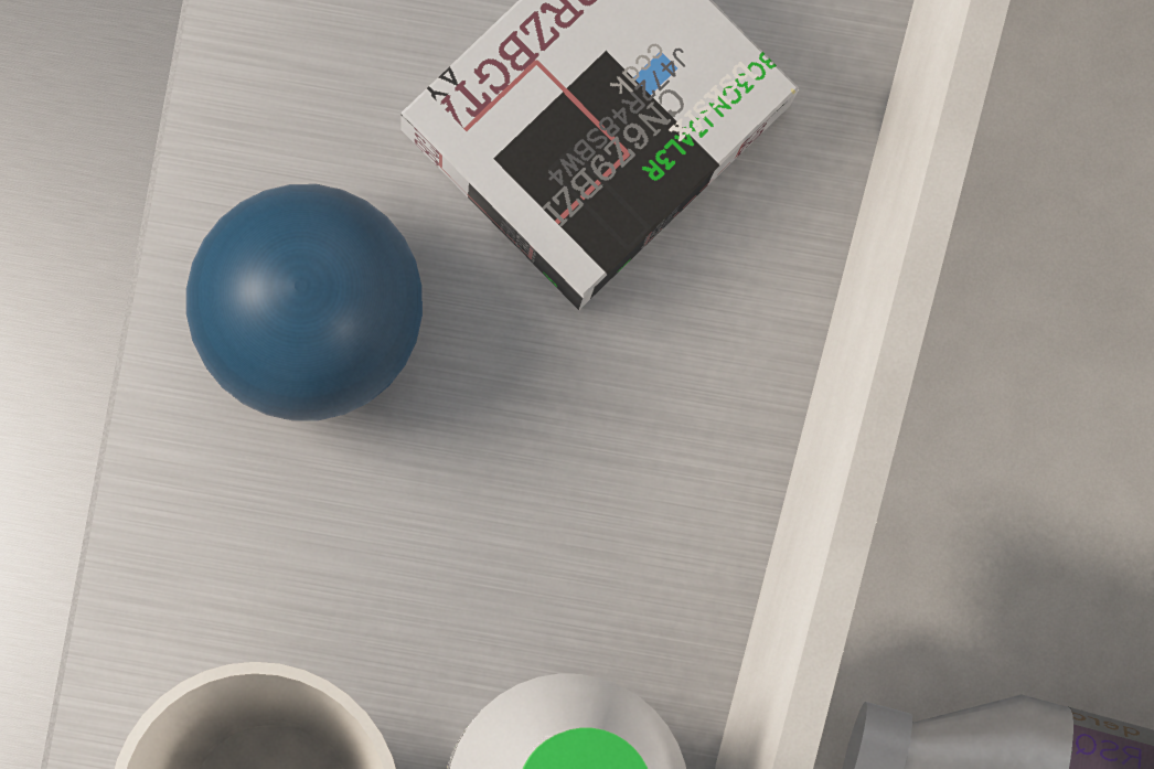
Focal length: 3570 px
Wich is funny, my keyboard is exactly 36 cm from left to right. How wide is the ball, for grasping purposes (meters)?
0.065 m
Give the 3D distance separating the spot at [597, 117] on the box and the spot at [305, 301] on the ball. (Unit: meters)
0.108 m
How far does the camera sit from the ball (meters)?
0.97 m
